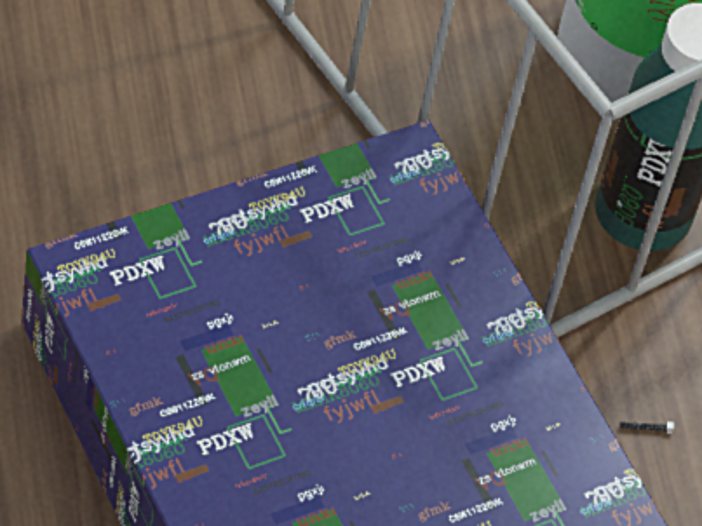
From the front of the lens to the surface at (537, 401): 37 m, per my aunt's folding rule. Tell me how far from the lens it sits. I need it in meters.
It looks closer to 1.38 m, so I'd double-check that 37 m.
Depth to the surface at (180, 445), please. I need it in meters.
1.35 m.
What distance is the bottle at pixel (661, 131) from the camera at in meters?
1.43 m.
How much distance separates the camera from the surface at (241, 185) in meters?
1.42 m.
